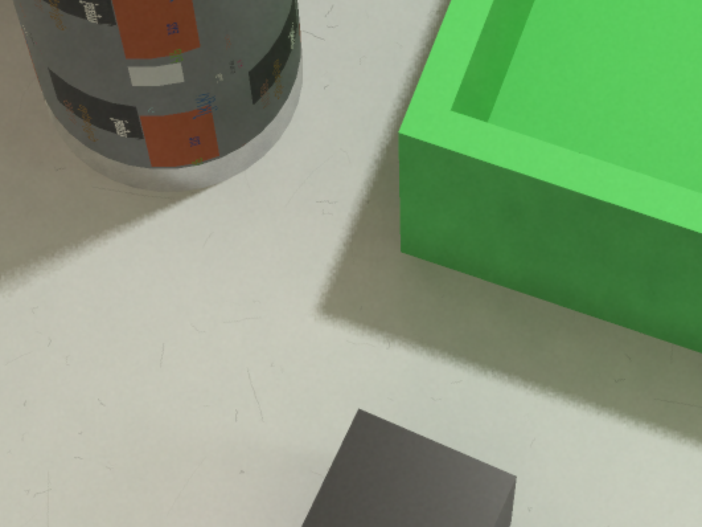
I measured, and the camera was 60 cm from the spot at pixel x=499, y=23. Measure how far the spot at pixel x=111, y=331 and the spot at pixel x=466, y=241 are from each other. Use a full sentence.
A string stretched from the spot at pixel x=111, y=331 to the spot at pixel x=466, y=241 would measure 8.8 cm.

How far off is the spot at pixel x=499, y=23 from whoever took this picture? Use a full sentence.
The spot at pixel x=499, y=23 sits 60 cm from the camera.

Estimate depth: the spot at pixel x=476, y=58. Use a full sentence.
In camera coordinates, the spot at pixel x=476, y=58 has a depth of 58.2 cm.

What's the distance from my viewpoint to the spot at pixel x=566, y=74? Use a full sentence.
The range from the camera to the spot at pixel x=566, y=74 is 64.5 cm.

